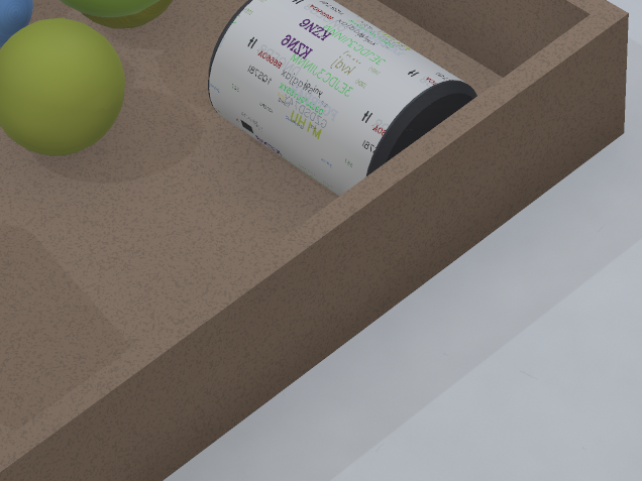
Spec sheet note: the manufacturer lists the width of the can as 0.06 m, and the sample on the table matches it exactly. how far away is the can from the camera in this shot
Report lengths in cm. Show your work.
Real size ≈ 6.0 cm, as given
Endpoints: (285, 159), (374, 26)
Size in pixels = sqrt((374 - 285)^2 + (159 - 26)^2) = 160 px
Focal length ≈ 3100 px
Distance from the camera = focal length * real size / size in pixels = 3100 * 6.0 / 160 = 116.2 cm
